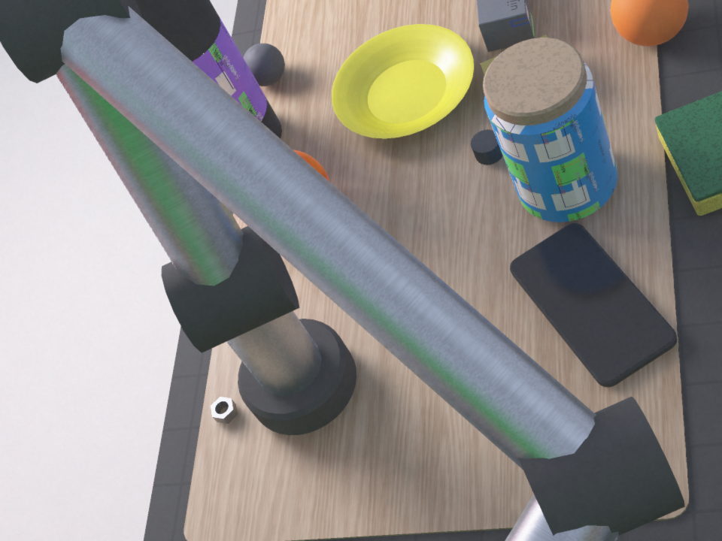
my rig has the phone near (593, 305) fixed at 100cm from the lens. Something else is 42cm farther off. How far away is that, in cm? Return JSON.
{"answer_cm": 142}
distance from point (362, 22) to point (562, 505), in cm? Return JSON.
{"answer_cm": 66.4}
